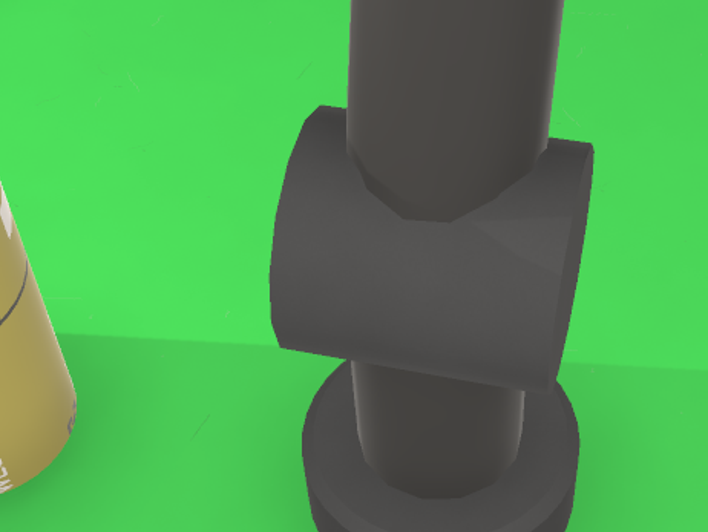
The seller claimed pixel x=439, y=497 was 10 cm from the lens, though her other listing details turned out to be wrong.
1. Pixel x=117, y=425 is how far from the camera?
Depth: 50 cm.
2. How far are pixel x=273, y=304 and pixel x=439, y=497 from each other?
Around 10 cm, point to point.
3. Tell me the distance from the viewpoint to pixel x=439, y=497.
43 cm from the camera.
